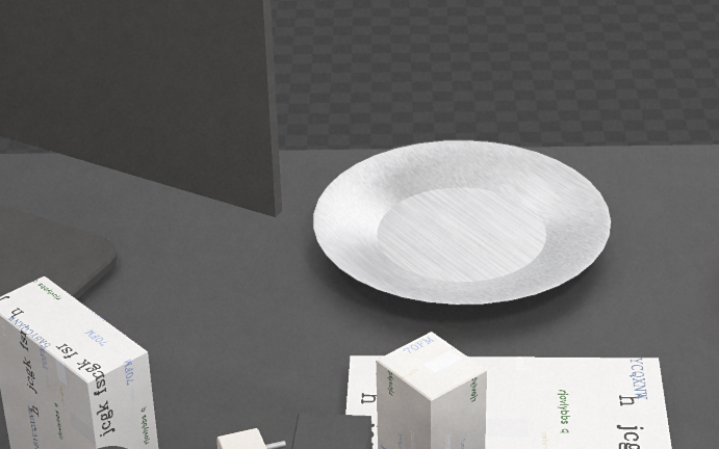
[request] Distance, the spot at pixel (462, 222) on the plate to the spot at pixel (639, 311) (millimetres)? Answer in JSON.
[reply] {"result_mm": 164}
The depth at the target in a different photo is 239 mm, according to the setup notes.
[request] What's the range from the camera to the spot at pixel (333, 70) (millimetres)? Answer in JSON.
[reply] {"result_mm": 3495}
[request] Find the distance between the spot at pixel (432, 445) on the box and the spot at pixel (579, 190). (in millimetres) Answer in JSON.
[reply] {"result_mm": 490}
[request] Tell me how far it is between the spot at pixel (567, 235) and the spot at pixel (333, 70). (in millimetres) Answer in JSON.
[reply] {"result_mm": 2164}
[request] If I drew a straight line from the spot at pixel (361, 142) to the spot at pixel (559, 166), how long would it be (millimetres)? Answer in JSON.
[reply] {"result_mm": 1852}
